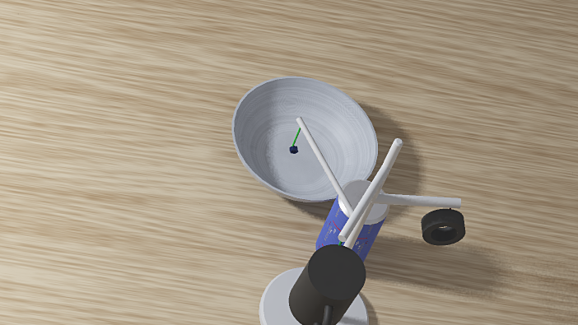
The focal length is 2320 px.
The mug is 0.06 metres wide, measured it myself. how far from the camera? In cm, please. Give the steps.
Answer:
Actual size = 6.0 cm, as given
Edges: (300, 276), (347, 308)
Size in the image = sqrt((347 - 300)**2 + (308 - 276)**2) = 57 px
Distance = focal length * actual size / size in the image = 2320 * 6.0 / 57 = 244.2 cm
